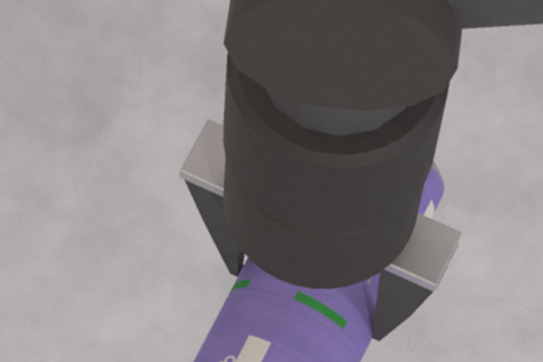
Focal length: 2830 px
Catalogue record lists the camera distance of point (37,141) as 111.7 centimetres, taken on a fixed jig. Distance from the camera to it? 111.7 centimetres.
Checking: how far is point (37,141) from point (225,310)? Around 32.9 centimetres.
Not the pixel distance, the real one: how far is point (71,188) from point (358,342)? Around 32.6 centimetres.
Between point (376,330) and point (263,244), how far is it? Around 8.9 centimetres.
